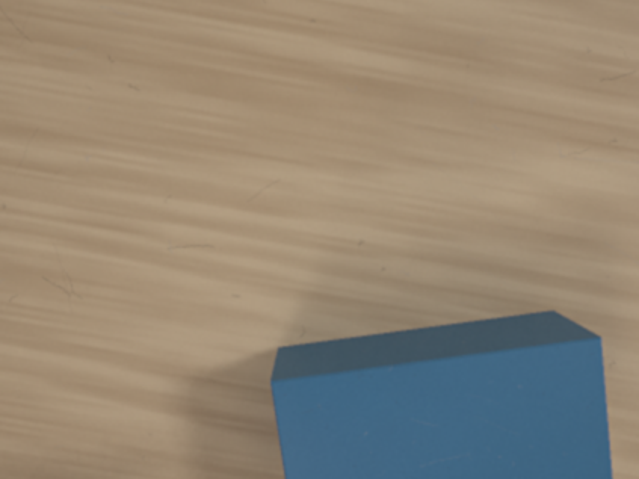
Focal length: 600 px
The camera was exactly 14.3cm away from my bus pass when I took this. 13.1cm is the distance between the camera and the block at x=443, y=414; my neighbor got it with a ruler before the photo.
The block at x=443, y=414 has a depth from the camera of 13.1cm.
